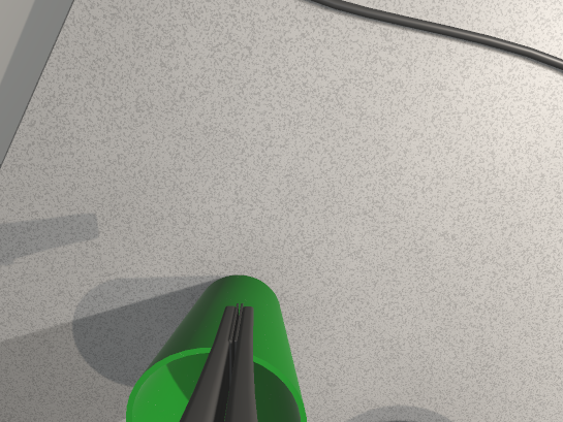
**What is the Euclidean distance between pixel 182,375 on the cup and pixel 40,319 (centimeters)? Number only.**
13.3

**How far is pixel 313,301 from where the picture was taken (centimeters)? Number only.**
28.5

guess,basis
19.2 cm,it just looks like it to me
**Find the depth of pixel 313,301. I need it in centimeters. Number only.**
28.5

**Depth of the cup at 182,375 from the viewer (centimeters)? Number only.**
24.2

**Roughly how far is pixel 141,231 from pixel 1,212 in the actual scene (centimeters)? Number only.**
9.8

